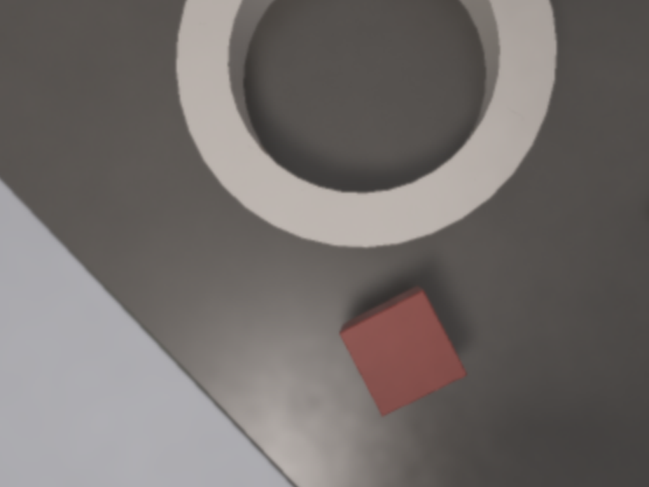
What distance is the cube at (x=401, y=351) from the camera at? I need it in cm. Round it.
Seen from the camera, the cube at (x=401, y=351) lies at a depth of 20 cm.
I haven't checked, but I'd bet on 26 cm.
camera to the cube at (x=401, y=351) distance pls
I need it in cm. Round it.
The distance between the lens and the cube at (x=401, y=351) is 20 cm.
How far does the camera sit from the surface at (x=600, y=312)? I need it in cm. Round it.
Seen from the camera, the surface at (x=600, y=312) lies at a depth of 22 cm.
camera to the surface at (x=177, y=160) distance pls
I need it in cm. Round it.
The depth at the surface at (x=177, y=160) is 23 cm.
